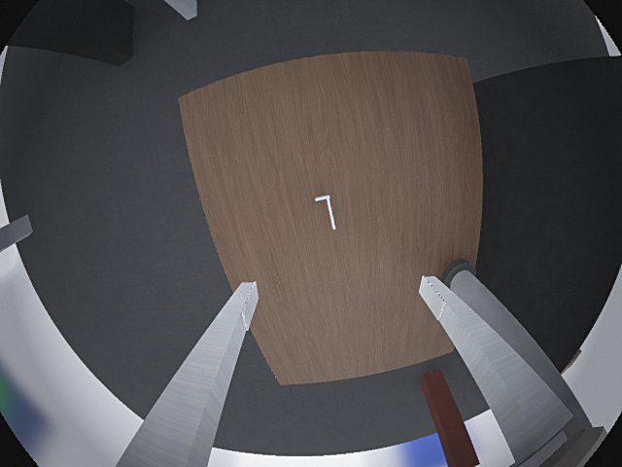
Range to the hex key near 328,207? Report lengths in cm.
35.4
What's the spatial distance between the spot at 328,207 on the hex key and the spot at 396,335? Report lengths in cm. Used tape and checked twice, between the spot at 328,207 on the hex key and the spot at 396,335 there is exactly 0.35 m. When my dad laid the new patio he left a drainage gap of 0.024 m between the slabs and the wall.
35
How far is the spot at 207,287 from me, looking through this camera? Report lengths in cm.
114.7
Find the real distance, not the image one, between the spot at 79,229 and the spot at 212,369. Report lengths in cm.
195.6
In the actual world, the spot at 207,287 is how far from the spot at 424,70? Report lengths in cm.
130.7
